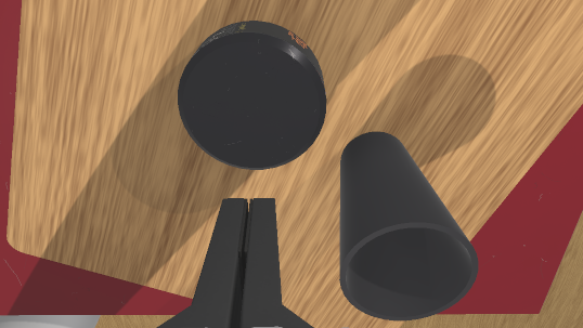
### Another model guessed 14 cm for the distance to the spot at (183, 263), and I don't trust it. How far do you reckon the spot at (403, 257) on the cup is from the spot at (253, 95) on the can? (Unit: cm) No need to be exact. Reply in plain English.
The direct distance between the spot at (403, 257) on the cup and the spot at (253, 95) on the can works out to 13 cm.

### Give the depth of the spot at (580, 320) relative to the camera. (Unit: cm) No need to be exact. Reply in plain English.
Measured from the camera, the spot at (580, 320) is 156 cm away.

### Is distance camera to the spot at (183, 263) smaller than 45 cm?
yes

